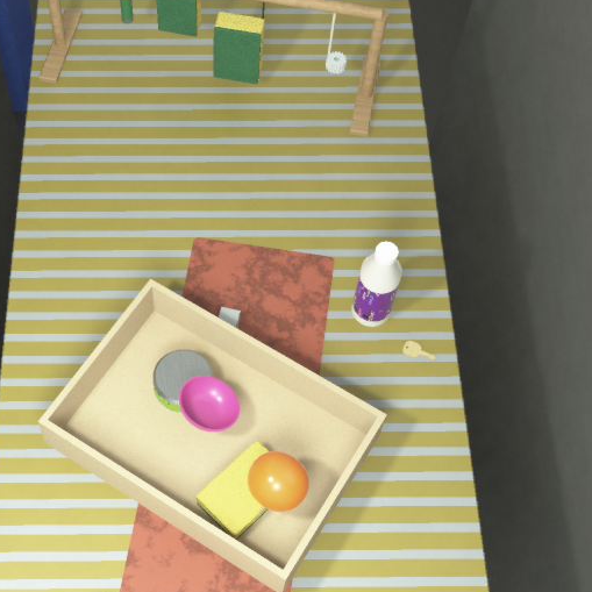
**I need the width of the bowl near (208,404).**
Close to 0.09 meters.

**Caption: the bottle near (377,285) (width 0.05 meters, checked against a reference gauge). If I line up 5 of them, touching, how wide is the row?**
It works out to 0.25 meters.

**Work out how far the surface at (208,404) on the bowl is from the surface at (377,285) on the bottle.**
I get 0.26 meters.

